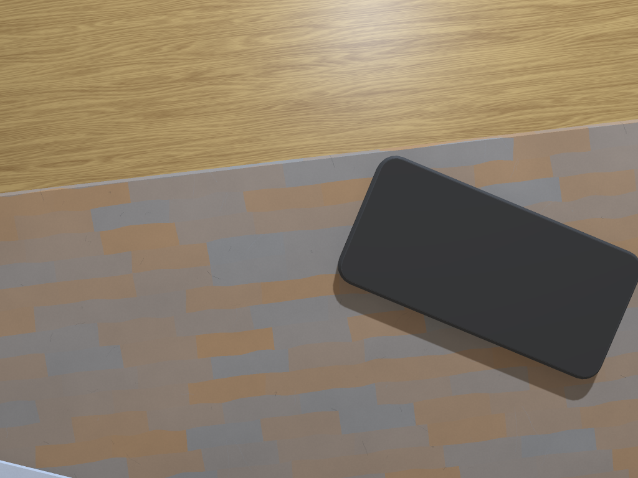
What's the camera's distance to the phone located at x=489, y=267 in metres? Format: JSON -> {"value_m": 0.261}
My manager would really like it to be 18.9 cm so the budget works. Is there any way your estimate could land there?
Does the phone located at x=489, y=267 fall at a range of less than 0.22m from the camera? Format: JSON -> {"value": false}
